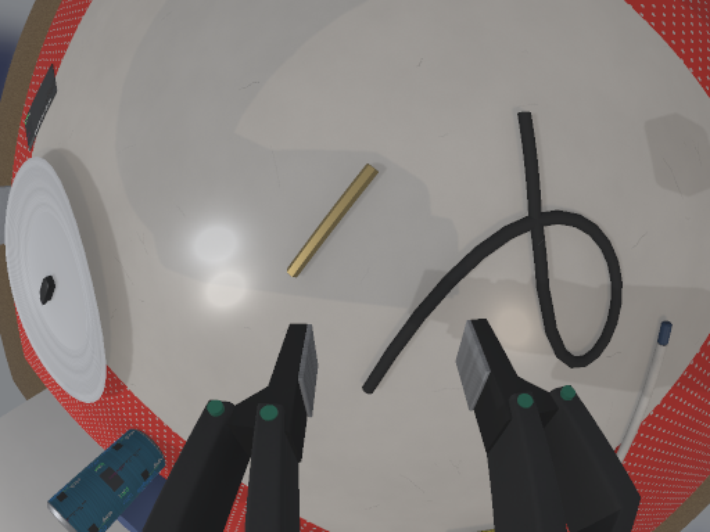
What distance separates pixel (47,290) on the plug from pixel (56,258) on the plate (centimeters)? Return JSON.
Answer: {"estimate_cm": 3.5}
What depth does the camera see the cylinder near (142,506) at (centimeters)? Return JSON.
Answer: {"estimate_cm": 20}
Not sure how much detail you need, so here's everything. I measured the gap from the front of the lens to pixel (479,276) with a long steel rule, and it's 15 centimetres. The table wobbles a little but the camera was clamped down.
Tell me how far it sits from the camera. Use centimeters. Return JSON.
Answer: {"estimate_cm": 15}
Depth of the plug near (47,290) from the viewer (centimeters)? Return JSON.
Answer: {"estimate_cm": 21.2}
